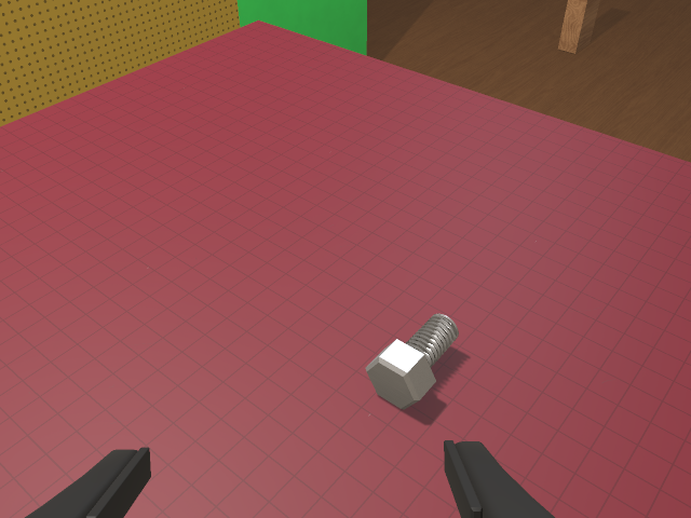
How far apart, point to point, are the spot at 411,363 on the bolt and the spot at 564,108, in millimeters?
About 1747 millimeters.

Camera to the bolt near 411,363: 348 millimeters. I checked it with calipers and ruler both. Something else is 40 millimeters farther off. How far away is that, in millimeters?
388 millimeters.

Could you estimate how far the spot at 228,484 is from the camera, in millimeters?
About 330 millimeters.

